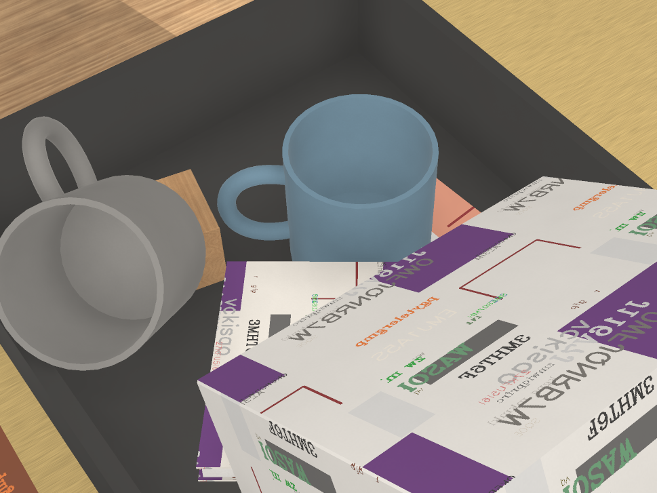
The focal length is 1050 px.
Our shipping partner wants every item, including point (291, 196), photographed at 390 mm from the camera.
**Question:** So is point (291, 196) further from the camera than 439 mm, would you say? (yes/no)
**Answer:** Yes

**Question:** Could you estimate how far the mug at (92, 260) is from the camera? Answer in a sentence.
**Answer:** Relative to the camera, the mug at (92, 260) sits at a depth of 543 mm.

